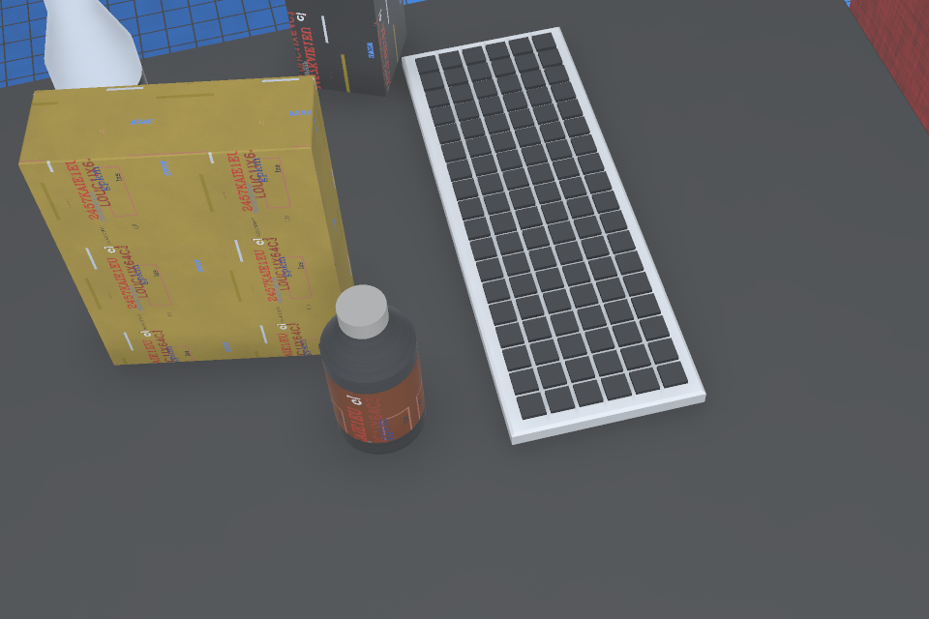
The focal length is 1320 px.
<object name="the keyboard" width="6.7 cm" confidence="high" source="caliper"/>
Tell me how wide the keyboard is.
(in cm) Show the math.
Physical size = 6.7 cm (from the question)
There's nothing to calculate: the width is 6.7 cm.
